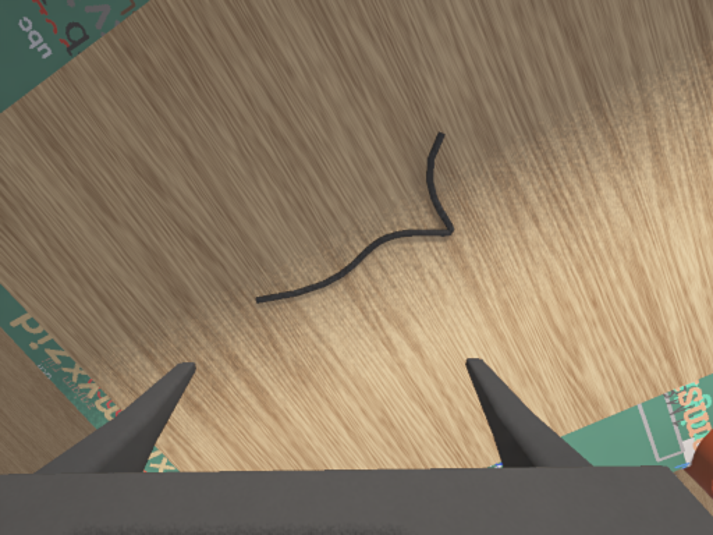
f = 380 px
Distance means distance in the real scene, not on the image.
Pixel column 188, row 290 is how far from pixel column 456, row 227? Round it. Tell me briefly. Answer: About 7 inches.
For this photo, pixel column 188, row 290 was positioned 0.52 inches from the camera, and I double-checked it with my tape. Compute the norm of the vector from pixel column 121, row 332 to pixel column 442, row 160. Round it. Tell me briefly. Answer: Around 9 inches.
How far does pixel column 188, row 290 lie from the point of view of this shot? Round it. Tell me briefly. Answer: That 0.52 inches doesn't fit this picture. I'd estimate 10 inches.
